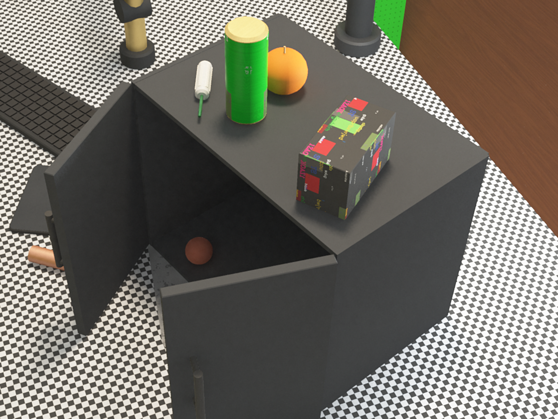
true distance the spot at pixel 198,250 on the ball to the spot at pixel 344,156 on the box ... 44 cm
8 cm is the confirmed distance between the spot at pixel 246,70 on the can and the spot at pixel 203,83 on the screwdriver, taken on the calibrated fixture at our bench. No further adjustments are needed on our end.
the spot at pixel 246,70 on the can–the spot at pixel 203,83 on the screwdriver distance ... 8 cm
